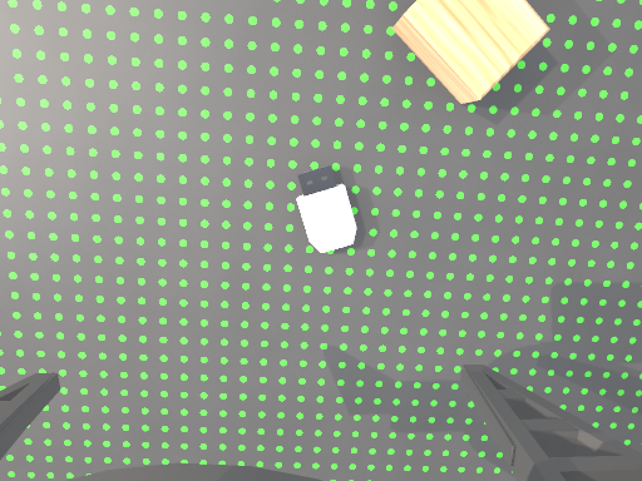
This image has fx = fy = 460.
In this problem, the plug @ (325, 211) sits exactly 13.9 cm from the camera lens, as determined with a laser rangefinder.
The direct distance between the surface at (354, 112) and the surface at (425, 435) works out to 11.5 cm.
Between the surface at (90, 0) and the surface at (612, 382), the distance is 20.9 cm.
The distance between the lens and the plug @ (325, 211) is 13.9 cm.
